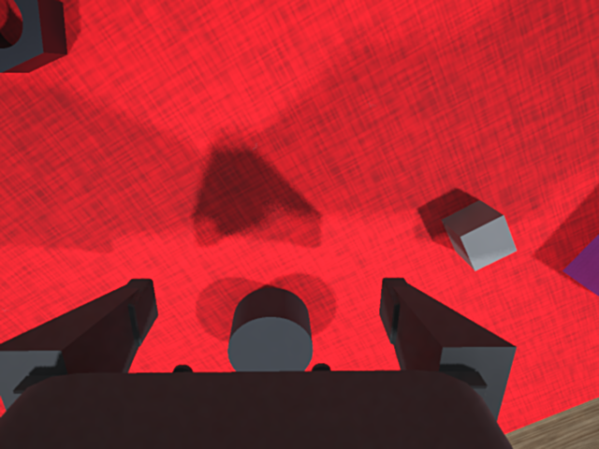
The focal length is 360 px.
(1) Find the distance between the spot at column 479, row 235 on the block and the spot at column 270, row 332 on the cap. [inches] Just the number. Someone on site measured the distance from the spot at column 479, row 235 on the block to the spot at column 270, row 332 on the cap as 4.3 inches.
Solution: 4.3
